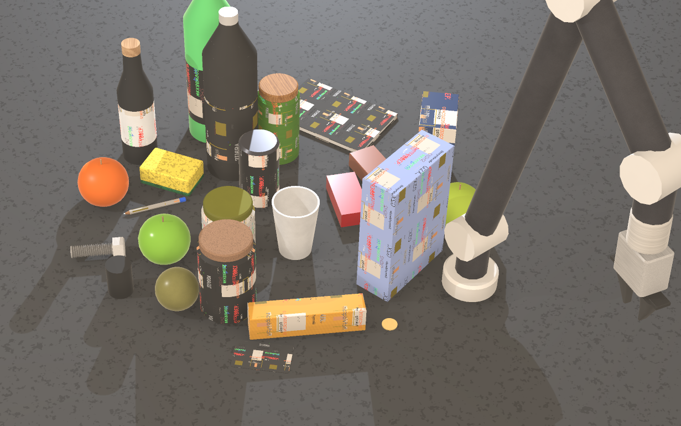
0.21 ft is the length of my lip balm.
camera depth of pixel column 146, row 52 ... 8.1 ft.
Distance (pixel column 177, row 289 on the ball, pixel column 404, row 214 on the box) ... 1.2 ft.
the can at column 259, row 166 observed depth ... 6.9 ft.
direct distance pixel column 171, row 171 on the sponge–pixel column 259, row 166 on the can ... 0.6 ft.
